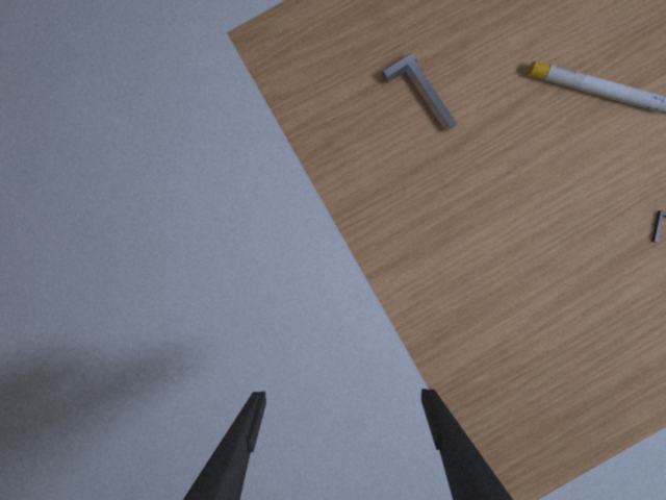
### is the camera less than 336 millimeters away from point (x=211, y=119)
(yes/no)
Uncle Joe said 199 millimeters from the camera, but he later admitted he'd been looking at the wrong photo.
yes

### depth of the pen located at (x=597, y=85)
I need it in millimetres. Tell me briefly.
Maybe 263 millimeters.

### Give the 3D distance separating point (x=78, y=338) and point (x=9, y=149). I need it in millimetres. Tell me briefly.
About 144 millimeters, straight-line.

